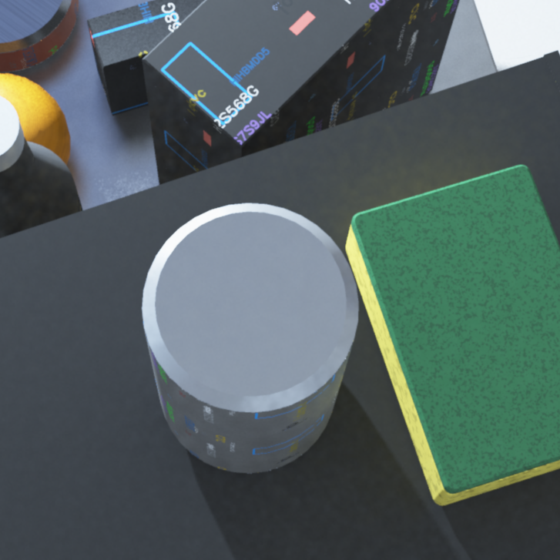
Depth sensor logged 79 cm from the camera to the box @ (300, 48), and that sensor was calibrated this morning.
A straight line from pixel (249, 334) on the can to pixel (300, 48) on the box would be 28 cm long.
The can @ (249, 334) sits 54.4 cm from the camera.
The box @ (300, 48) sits 79 cm from the camera.
